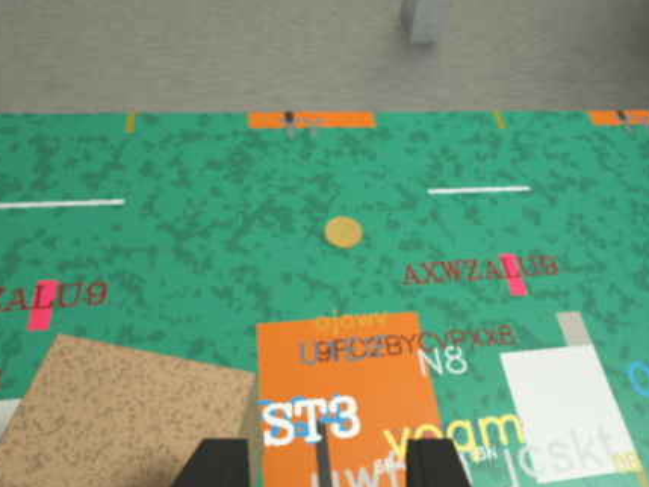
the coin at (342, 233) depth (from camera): 31.2 cm
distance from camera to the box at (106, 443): 14.8 cm
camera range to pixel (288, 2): 174.1 cm
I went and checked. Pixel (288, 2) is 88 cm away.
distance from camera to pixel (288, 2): 88 cm
